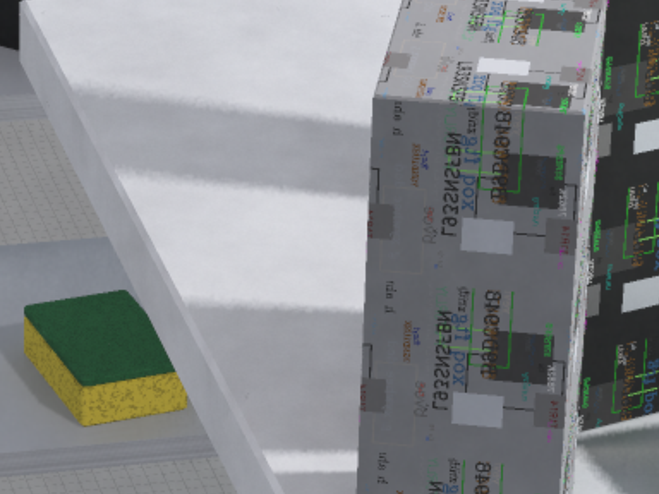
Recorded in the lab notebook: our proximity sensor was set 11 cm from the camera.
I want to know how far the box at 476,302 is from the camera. 115.6 cm.
